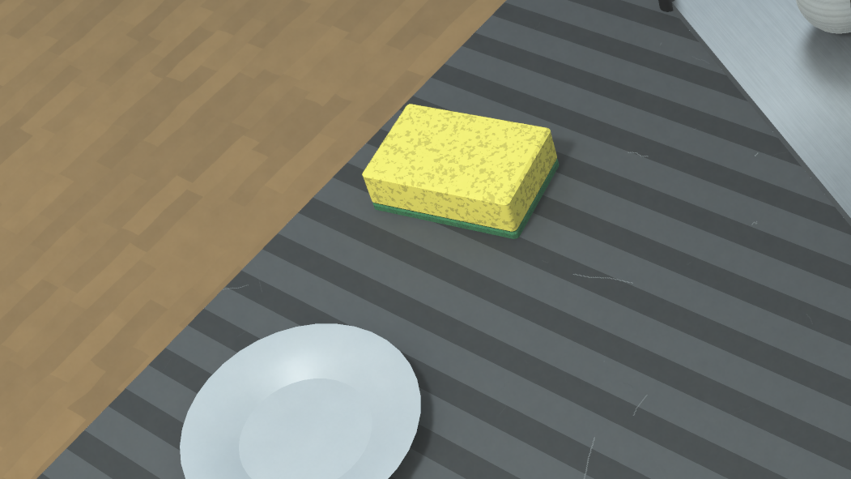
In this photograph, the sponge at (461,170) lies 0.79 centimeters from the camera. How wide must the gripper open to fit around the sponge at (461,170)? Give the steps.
0.79 centimeters can't be right, so I'll go by the picture.
Depth ≈ 108.8 cm
Endpoints: (448, 225), (472, 115)
Size in pixels = √((472 - 448)² + (225 - 115)²) = 113 px
Focal length ≈ 1700 px
Real size = depth × size in pixels / focal length = 108.8 × 113 / 1700 = 7.2 cm
